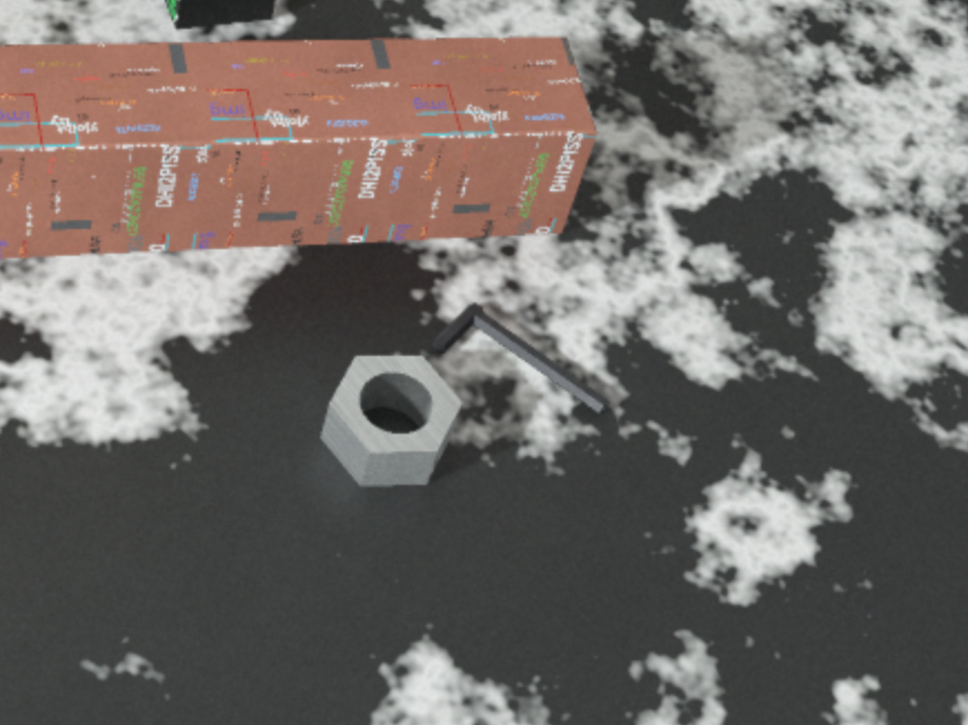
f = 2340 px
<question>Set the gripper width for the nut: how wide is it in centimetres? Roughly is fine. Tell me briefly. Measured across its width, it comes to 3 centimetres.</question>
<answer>3 centimetres, as you mentioned.</answer>
